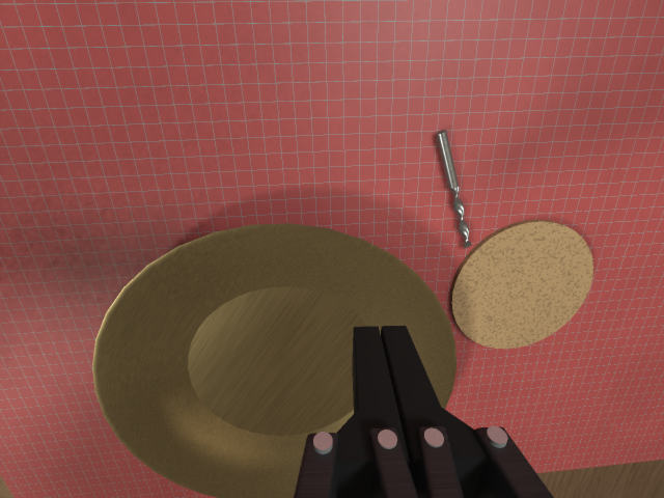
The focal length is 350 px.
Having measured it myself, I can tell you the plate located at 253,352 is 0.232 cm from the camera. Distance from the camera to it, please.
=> Roughly 0.232 m. The 0.232 cm figure must have the wrong number or unit.
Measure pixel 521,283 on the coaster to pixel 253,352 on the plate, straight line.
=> approximately 0.183 m
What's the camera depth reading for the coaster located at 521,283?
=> approximately 0.23 m
